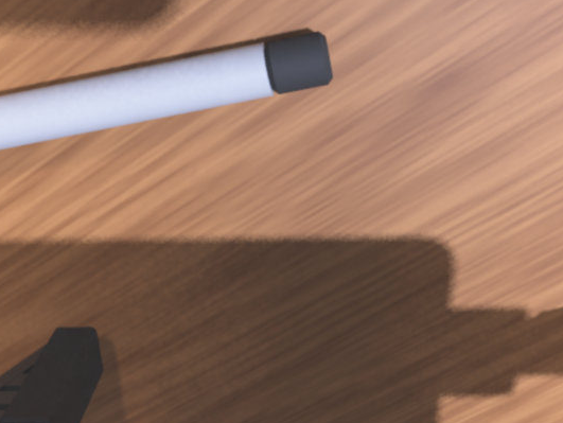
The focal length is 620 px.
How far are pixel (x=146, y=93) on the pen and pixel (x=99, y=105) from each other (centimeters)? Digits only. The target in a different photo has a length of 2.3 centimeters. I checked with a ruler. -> 0.8
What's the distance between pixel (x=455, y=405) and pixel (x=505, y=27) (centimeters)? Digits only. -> 8.3
